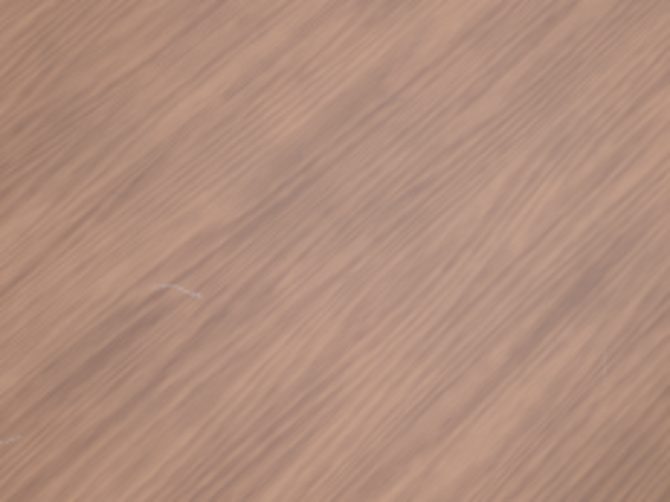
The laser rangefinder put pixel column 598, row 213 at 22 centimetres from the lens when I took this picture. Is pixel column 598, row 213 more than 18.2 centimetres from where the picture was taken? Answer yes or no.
Yes.

